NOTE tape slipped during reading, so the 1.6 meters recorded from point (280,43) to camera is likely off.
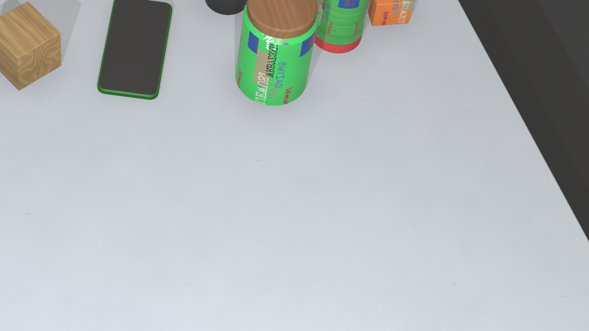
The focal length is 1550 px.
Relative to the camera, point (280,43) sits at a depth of 1.65 meters.
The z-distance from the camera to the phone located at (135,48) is 1.76 meters.
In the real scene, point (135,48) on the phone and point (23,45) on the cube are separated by 0.14 meters, point to point.
